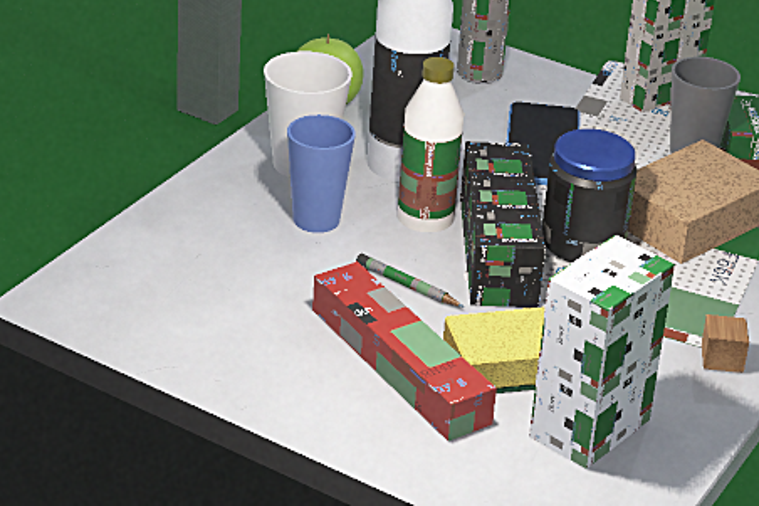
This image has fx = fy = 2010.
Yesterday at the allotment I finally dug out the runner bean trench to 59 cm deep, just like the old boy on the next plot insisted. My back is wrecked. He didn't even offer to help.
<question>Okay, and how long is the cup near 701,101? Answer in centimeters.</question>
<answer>Along its longest axis, the cup near 701,101 measures 9 cm.</answer>
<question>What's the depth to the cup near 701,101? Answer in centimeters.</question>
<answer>The distance from the camera to the cup near 701,101 is 209 cm.</answer>
